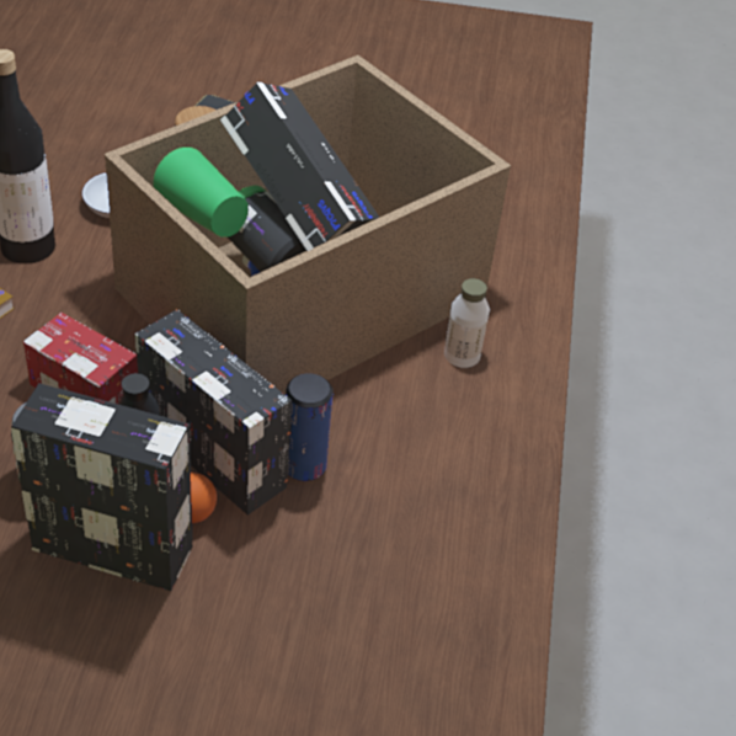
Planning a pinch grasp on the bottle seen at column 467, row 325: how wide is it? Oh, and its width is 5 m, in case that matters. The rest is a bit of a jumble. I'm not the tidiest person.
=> It looks closer to 5 cm, so I'd double-check that 5 m.
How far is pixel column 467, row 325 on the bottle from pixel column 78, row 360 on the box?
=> 48 cm
